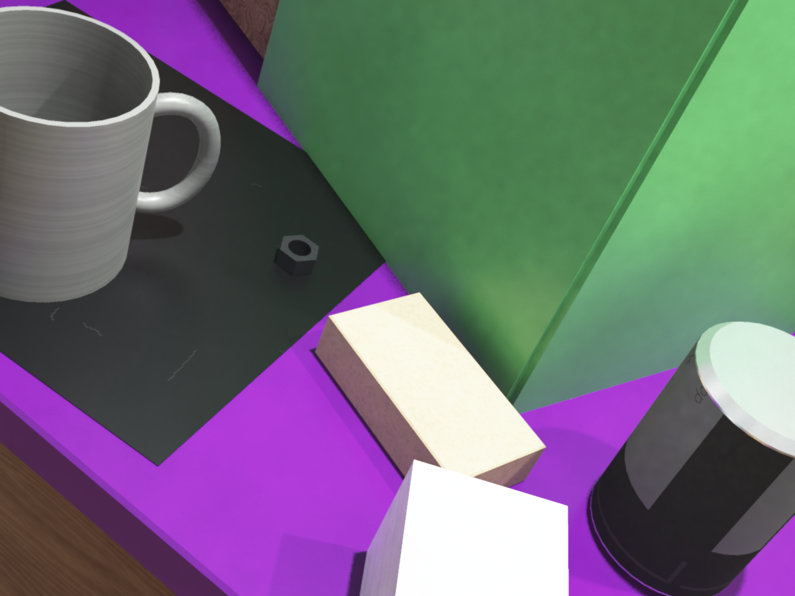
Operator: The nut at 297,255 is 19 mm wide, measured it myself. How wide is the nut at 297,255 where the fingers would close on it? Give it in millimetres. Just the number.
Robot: 19
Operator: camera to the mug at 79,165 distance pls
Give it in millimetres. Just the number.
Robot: 433
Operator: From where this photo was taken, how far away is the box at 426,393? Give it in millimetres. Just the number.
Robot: 476
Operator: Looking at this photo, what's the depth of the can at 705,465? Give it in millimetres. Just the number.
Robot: 420
